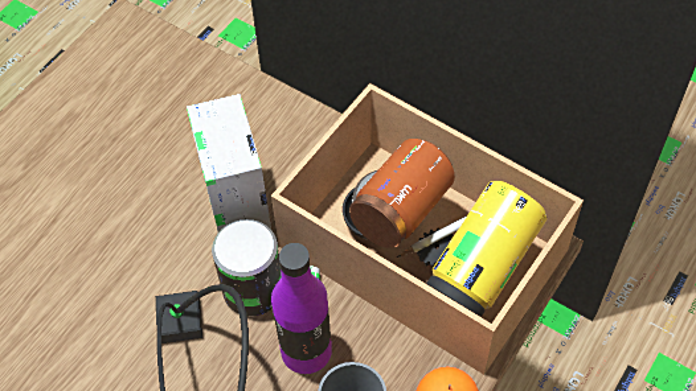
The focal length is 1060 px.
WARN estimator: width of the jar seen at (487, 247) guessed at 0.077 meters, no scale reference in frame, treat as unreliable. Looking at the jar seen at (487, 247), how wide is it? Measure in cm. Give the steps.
Distance from the camera ≈ 117.8 cm
Opposite edges: (460, 228), (516, 265)
Apparent size = √((516 − 460)² + (265 − 228)²) = 67 px
True size = distance from the camera × apparent size ÷ focal length = 117.8 × 67 ÷ 1060 = 7.4 cm
